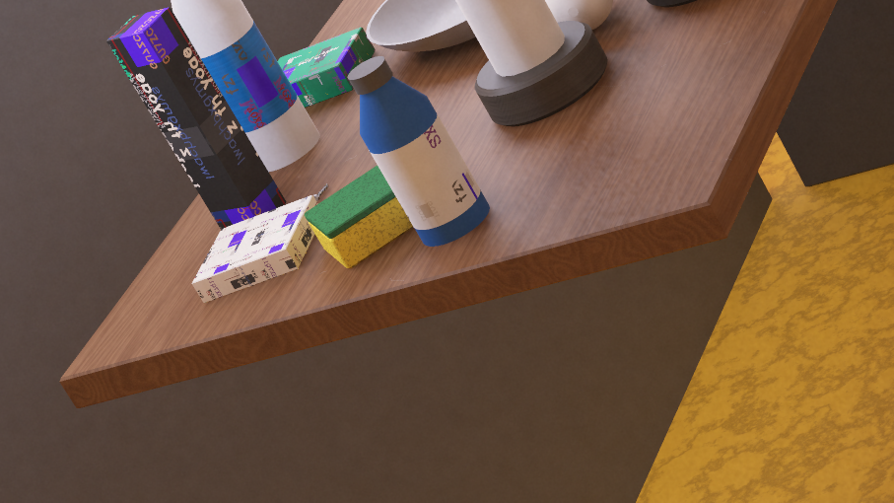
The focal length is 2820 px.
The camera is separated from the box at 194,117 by 7.3 ft.
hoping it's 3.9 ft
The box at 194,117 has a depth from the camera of 7.3 ft.
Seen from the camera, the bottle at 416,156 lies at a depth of 6.6 ft.
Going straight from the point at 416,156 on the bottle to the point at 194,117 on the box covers 0.9 ft.
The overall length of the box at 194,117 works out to 0.6 ft.
